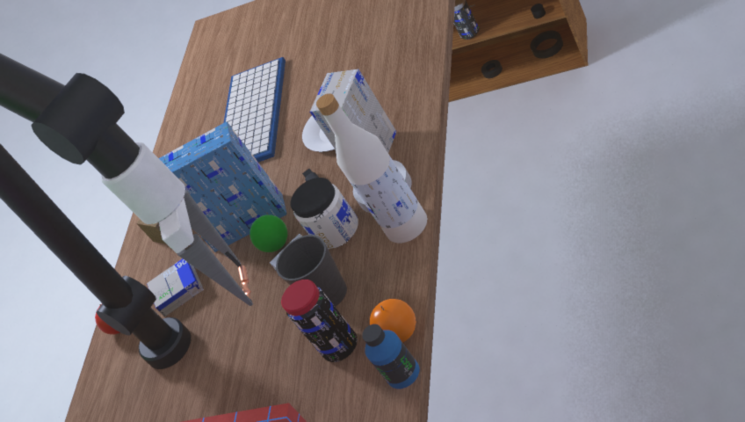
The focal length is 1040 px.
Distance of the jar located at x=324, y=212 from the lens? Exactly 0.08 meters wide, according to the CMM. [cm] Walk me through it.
True size ≈ 8.0 cm (your figure)
Opposite edges: (304, 227), (344, 198)
Apparent size = √((344 - 304)² + (227 - 198)²) = 49 px
Distance = focal length × true size / apparent size = 1040 × 8.0 / 49 = 169.8 cm
